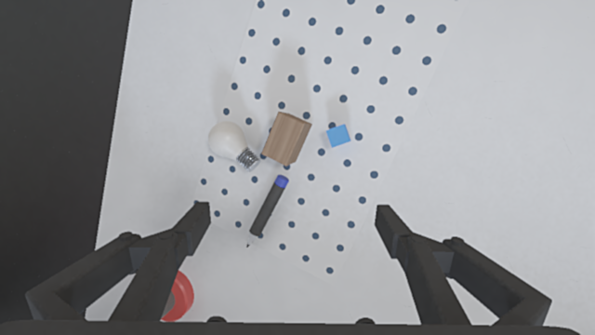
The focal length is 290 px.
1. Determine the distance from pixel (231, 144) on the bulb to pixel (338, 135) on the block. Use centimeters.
14.5 cm
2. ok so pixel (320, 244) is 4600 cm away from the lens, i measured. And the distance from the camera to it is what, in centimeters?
It looks closer to 42.4 cm, so I'd double-check that 4600 cm.
